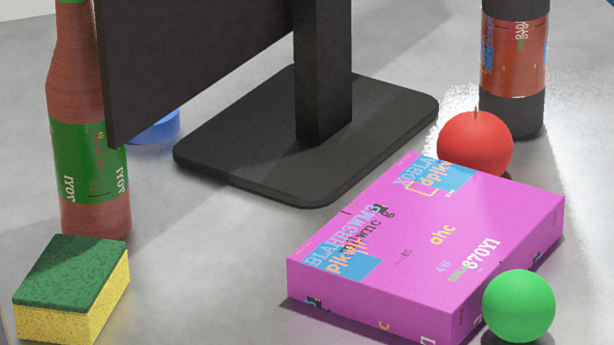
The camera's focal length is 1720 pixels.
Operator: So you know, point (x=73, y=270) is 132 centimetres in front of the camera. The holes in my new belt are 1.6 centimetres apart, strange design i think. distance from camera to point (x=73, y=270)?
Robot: 132 centimetres
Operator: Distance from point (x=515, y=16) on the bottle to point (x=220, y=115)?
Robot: Approximately 29 centimetres
